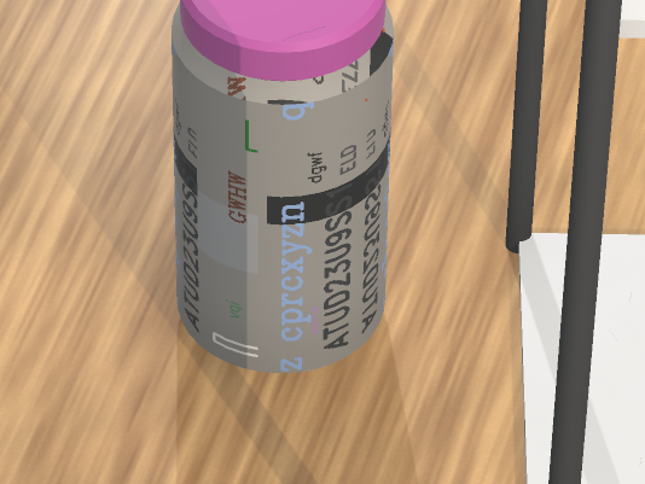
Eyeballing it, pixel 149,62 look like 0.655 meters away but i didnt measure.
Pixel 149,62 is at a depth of 1.334 meters.
